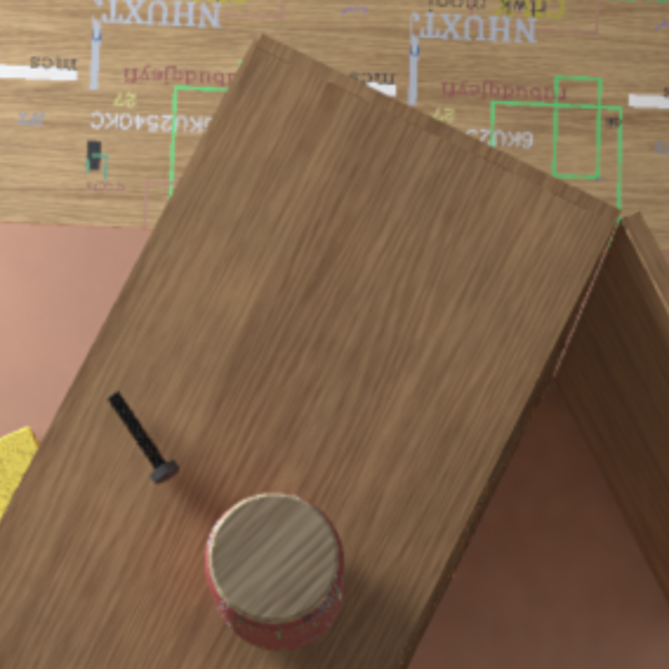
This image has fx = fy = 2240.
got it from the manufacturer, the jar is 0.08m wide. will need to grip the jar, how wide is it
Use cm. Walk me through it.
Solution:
True span ≈ 8.0 cm, as given
There's nothing to calculate: the width is 8.0 cm.
